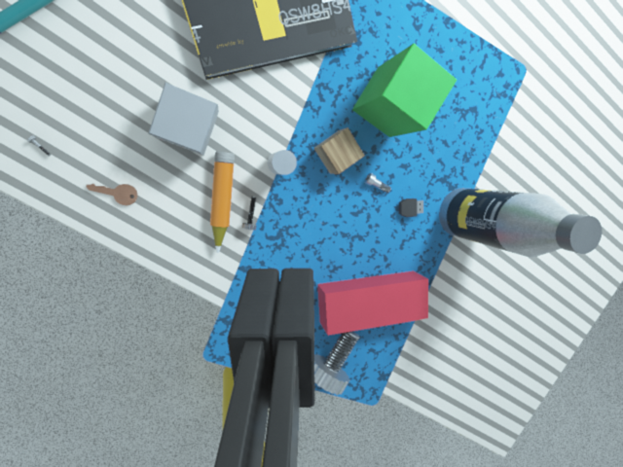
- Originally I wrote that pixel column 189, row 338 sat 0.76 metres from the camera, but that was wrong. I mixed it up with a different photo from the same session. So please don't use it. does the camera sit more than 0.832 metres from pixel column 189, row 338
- yes
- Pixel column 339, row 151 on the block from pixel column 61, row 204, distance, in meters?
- around 0.263 metres
